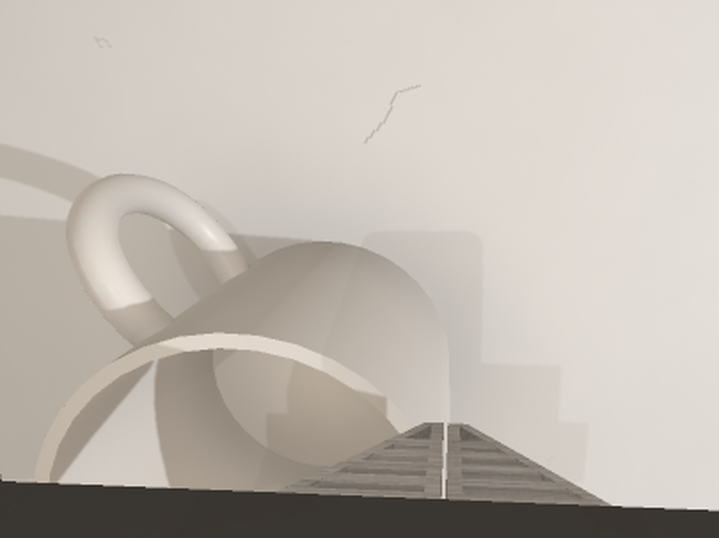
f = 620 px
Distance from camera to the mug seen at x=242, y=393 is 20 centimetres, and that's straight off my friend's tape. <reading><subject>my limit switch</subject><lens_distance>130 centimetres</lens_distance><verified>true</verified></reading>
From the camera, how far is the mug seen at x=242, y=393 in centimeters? 20
